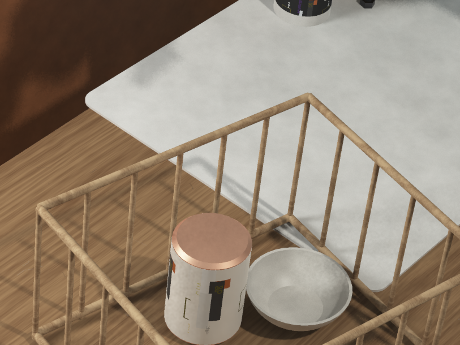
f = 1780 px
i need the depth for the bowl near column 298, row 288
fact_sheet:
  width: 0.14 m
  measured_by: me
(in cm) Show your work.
True span ≈ 14.0 cm (as stated)
Opposite edges: (247, 282), (351, 296)
Apparent span = √((351 − 247)² + (296 − 282)²) = 105 px
Distance from the camera = focal length × true span ÷ apparent span = 1780 × 14.0 ÷ 105 = 237.3 cm
